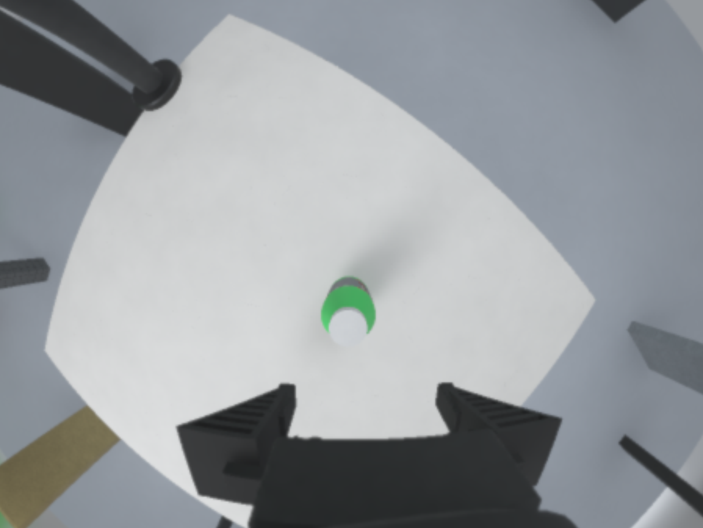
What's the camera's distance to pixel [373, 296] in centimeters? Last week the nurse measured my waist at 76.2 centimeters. about 38 centimeters
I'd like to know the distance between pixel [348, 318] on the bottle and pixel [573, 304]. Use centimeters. about 38.5 centimeters
